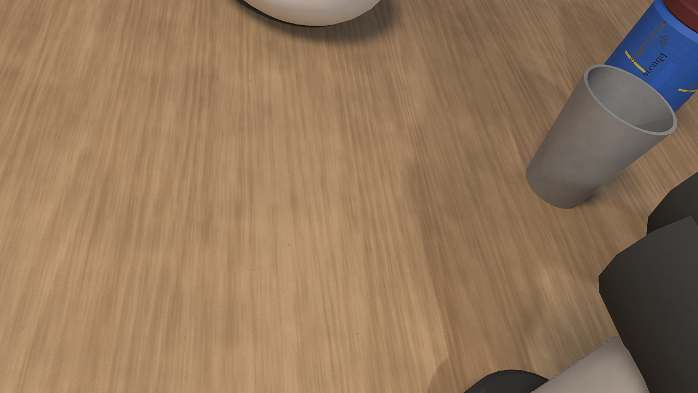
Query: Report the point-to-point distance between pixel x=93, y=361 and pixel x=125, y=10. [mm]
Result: Just about 312 mm.
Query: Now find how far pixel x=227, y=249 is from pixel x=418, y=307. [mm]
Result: I get 132 mm.
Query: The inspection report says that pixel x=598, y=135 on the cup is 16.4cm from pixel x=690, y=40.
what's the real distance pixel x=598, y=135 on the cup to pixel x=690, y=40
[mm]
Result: I'll go with the given 164 mm.
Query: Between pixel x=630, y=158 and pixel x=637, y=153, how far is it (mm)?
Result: Straight line: 6 mm.
